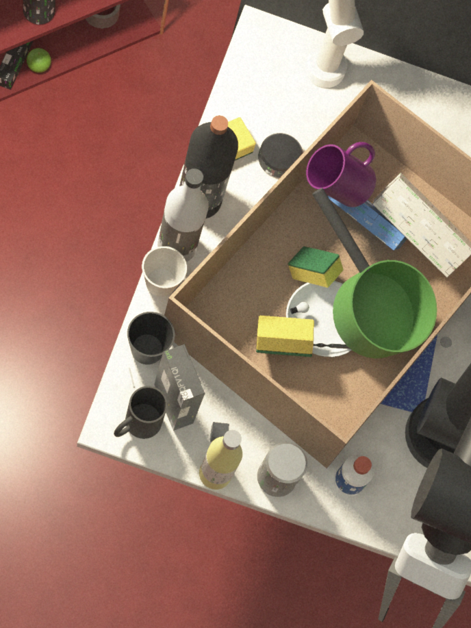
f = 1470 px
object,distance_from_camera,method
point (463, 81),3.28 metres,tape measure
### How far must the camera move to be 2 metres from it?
1.28 metres

